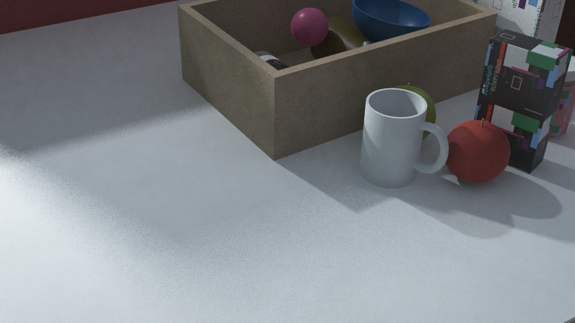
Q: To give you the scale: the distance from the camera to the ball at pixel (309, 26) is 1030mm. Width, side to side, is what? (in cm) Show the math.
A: Distance = 103.0 cm (your figure)
Edge pixels: (290, 26), (328, 26)
Span in pixels = 328 − 290 = 38 px
Focal length ≈ 700 px
Actual span = distance × span in pixels ÷ focal length = 103.0 × 38 ÷ 700 = 5.6 cm
